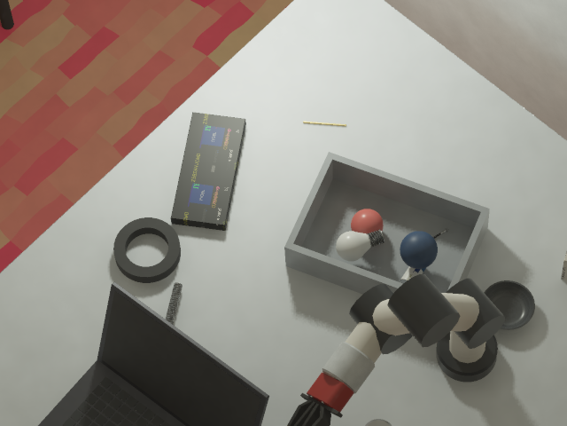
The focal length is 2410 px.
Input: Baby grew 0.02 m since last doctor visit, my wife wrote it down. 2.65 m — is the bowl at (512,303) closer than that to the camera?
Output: no
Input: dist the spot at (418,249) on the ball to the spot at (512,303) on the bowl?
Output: 0.19 m
